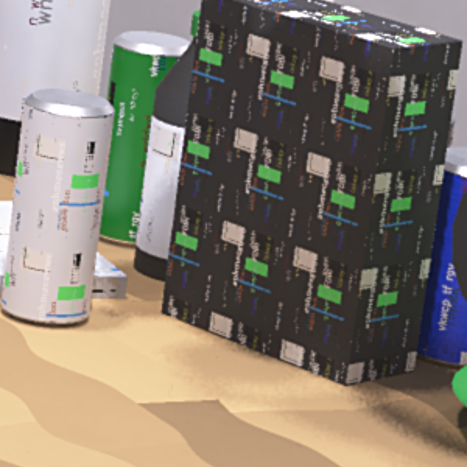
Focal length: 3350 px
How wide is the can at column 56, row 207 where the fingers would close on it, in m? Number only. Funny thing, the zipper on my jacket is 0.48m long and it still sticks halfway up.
0.05
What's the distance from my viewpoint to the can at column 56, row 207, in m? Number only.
1.95
